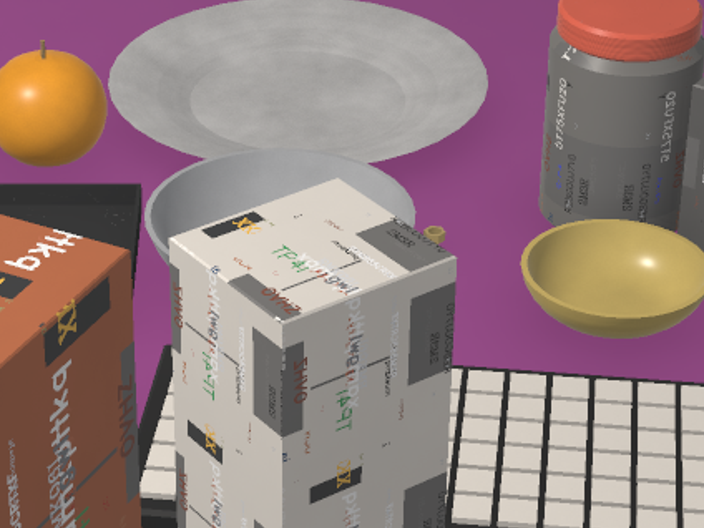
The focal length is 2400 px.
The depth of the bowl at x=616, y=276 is 118.9 cm.
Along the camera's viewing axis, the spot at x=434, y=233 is 122.9 cm out.
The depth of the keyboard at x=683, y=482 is 102.6 cm.
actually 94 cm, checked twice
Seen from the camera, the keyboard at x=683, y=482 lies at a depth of 94 cm.
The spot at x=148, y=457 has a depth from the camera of 94.6 cm.
